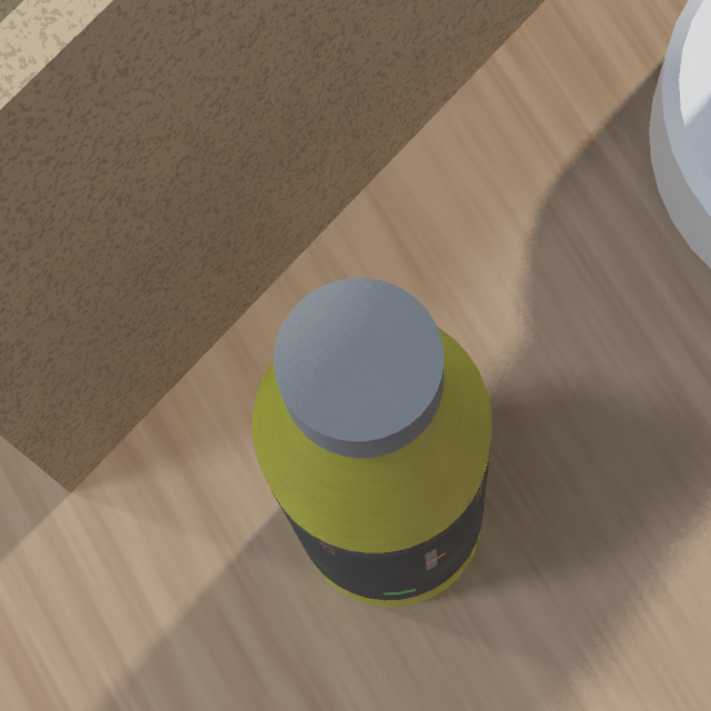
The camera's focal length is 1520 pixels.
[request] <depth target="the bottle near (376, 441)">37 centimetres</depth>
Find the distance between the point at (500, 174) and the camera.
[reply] 61.1 centimetres
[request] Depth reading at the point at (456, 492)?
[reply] 42.2 centimetres
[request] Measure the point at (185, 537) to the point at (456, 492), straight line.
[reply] 18.2 centimetres
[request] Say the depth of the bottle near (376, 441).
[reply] 37 centimetres
